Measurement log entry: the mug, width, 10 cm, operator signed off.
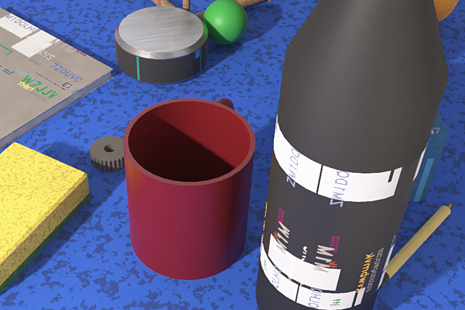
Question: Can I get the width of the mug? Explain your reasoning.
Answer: Actual size ≈ 10.0 cm (as stated)
Answer: 10.0 cm
